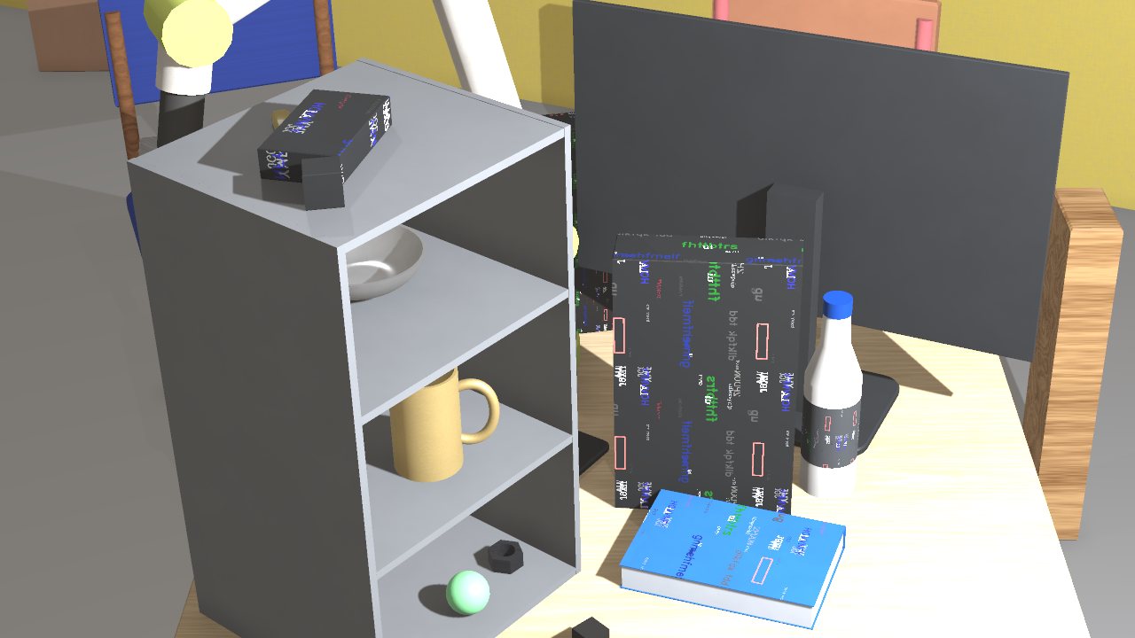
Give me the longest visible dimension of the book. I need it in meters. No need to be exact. 0.2 metres
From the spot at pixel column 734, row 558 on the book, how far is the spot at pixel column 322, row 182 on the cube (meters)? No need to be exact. 0.6 metres
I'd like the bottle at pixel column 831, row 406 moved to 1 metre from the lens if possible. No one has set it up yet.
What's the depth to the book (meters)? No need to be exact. 1.8 metres
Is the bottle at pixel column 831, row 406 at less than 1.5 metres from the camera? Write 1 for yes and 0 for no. 0
